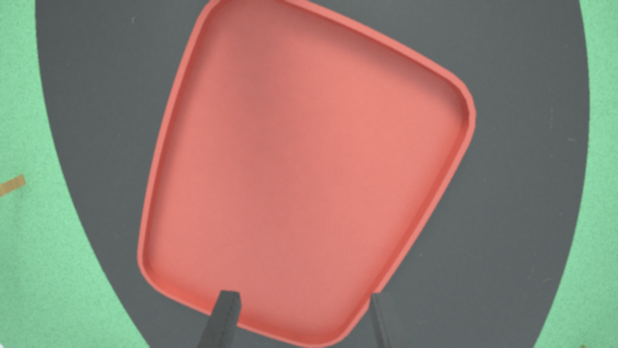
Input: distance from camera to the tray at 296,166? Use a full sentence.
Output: The z-distance from the camera to the tray at 296,166 is 21.3 centimetres.
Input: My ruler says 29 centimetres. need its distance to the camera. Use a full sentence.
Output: The camera is separated from the tray at 296,166 by 29 centimetres.
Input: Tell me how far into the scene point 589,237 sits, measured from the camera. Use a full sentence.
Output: In camera coordinates, point 589,237 has a depth of 141.4 centimetres.
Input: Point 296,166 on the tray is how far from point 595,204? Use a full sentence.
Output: The vector from point 296,166 on the tray to point 595,204 has a length of 230.1 centimetres.
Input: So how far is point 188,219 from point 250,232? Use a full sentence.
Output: In the real scene, point 188,219 and point 250,232 are separated by 7.4 centimetres, point to point.
